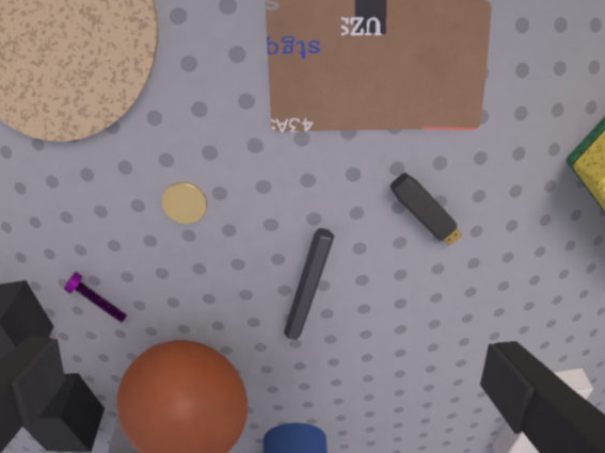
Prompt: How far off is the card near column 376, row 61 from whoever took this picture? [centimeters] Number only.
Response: 17

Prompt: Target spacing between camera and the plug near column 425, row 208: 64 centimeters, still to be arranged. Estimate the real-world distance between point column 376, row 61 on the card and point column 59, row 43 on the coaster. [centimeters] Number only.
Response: 12

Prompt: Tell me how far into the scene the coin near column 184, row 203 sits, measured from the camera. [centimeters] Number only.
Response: 19

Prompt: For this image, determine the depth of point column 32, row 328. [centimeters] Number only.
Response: 21

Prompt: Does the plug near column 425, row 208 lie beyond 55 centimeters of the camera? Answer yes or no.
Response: no

